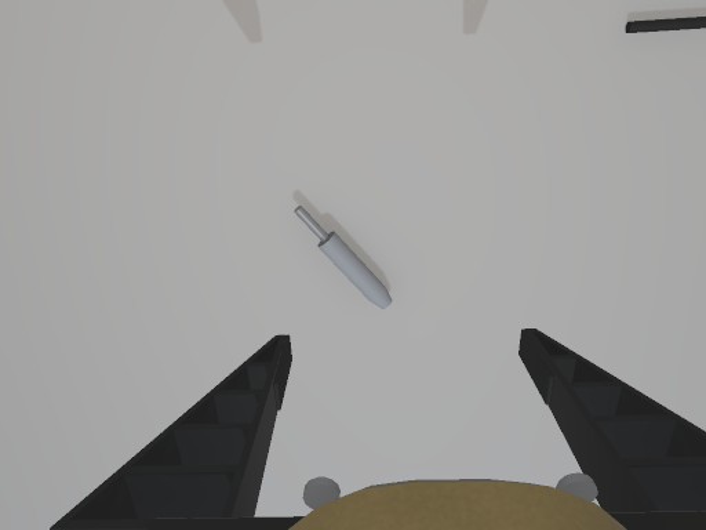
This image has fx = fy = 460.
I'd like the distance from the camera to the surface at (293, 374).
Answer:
235 mm
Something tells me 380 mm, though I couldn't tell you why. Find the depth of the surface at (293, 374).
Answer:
235 mm
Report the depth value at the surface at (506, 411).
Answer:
243 mm
